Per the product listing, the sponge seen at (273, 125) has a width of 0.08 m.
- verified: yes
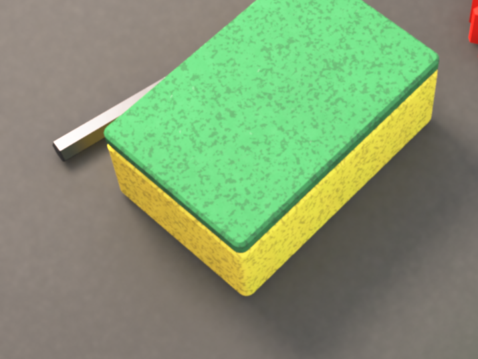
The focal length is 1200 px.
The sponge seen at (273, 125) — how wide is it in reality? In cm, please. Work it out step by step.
Real span: about 8.0 cm (your figure)
There's nothing to calculate: the width is 8.0 cm.
